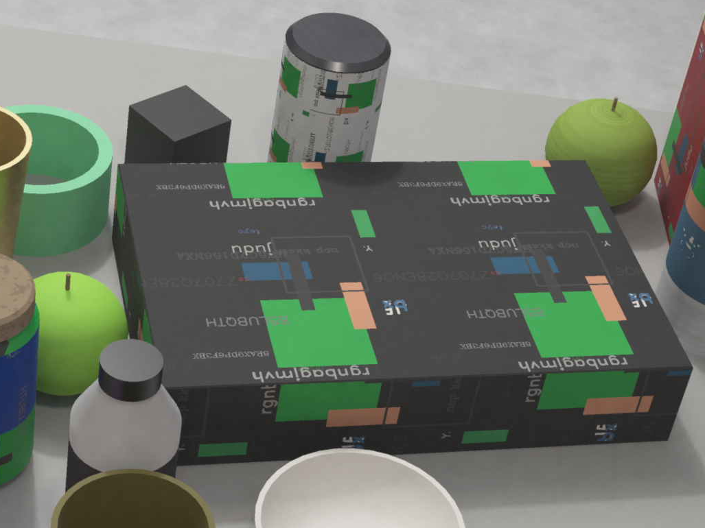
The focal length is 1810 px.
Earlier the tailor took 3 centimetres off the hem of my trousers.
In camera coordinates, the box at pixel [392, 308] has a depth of 101.7 centimetres.
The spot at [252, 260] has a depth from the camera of 103.2 centimetres.
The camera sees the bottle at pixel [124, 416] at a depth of 85.5 centimetres.
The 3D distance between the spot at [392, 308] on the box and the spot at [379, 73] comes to 16.8 centimetres.
